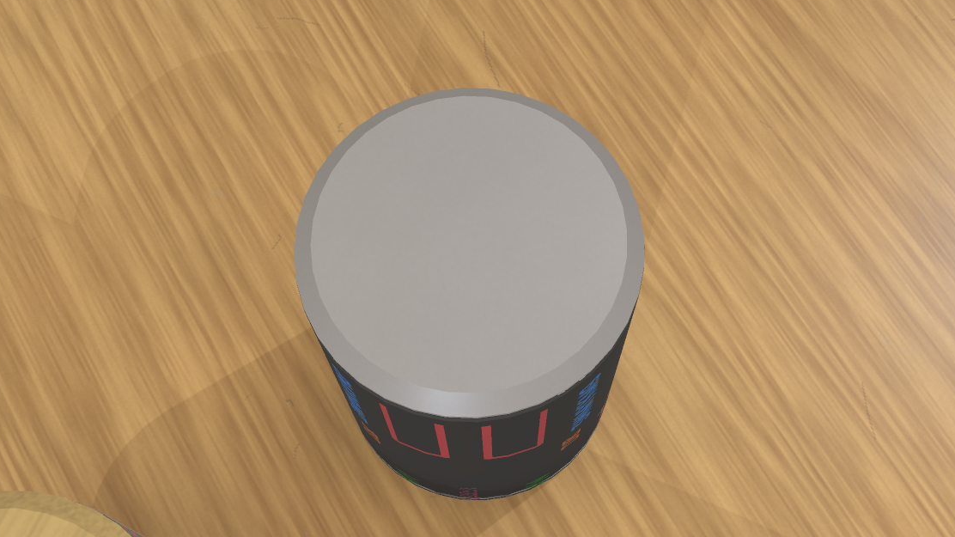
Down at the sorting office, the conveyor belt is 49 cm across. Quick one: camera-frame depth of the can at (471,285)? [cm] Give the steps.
Physical span ≈ 7.2 cm
Edge pixels: (328, 360), (639, 213)
Span in pixels = sqrt((639 - 328)^2 + (360 - 213)^2) = 344 px
Focal length ≈ 1330 px
Depth = focal length * physical span / span in pixels = 1330 * 7.2 / 344 = 27.8 cm
